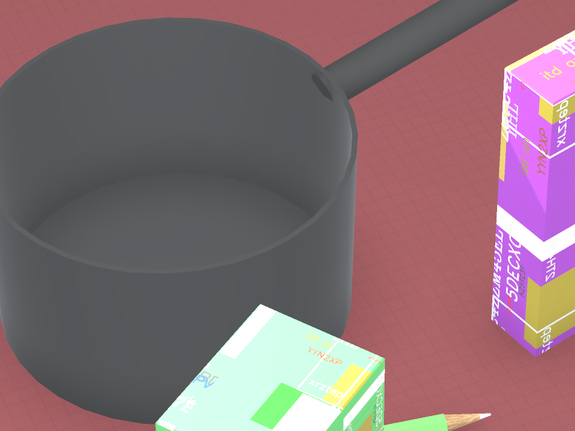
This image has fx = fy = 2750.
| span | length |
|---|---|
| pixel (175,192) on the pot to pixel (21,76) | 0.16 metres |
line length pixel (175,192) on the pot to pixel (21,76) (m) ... 0.16
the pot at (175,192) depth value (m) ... 1.86
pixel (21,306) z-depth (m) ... 1.7
